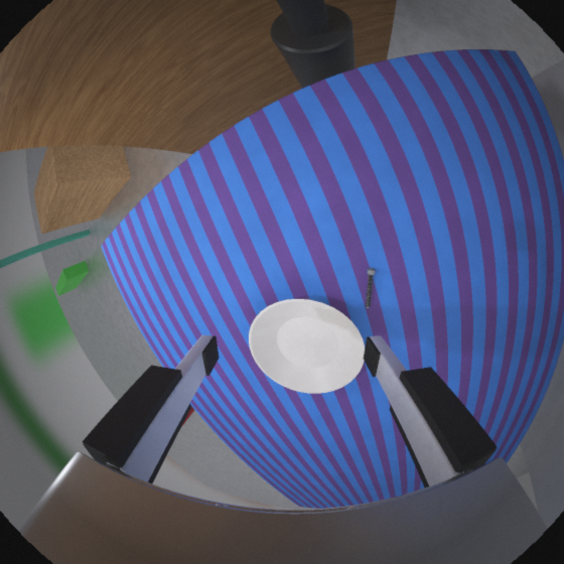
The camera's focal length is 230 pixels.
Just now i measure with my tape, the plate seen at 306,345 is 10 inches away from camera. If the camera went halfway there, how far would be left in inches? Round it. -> It works out to 5 inches.
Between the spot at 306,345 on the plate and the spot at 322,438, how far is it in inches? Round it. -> A straight line from the spot at 306,345 on the plate to the spot at 322,438 would be 8 inches long.
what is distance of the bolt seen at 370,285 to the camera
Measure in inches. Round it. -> In camera coordinates, the bolt seen at 370,285 has a depth of 8 inches.
